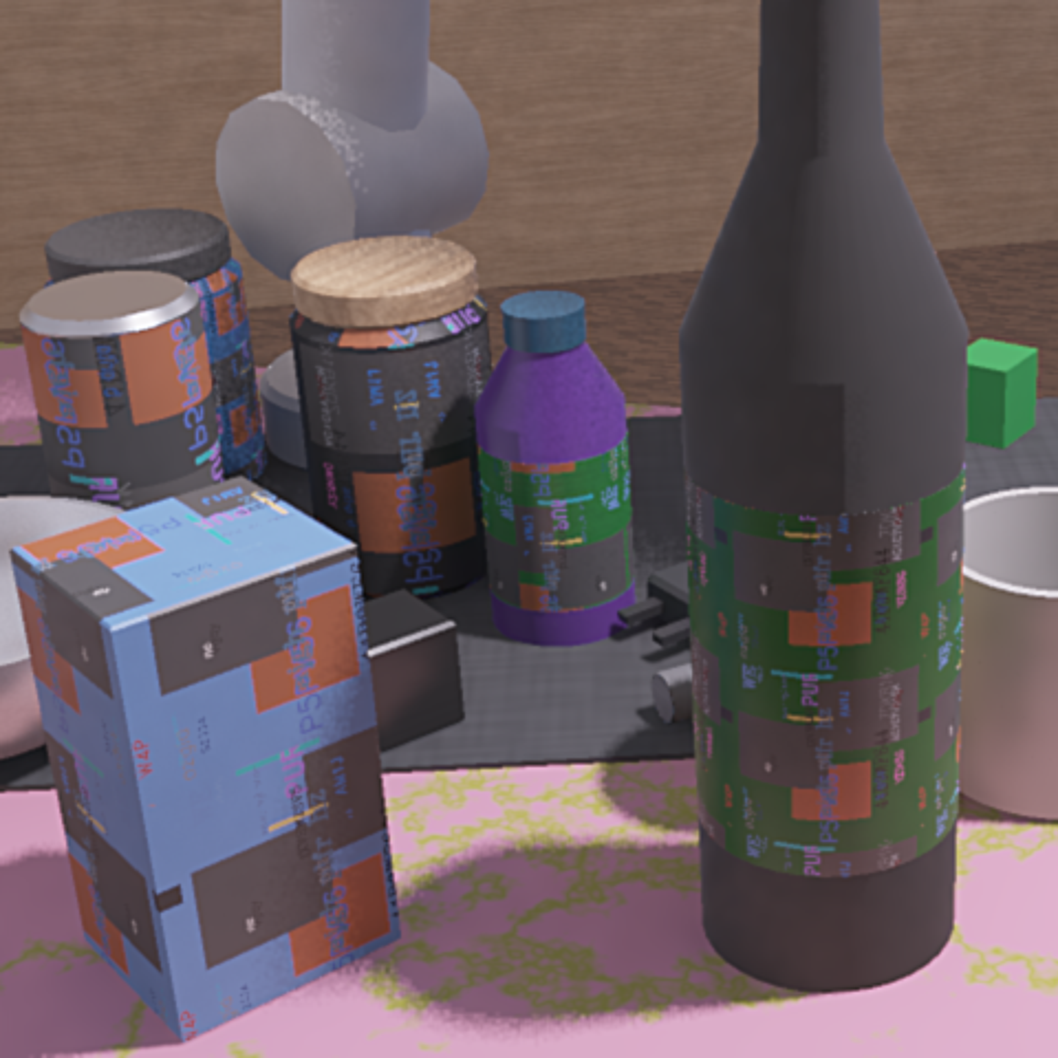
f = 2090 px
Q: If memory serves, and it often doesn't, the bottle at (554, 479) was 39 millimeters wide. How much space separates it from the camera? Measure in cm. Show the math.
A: Real size: about 5.3 cm
Opposite edges: (481, 473), (626, 464)
Size in pixels = sqrt((626 - 481)^2 + (473 - 464)^2) = 145 px
Distance = focal length * real size / size in pixels = 2090 * 5.3 / 145 = 76.4 cm
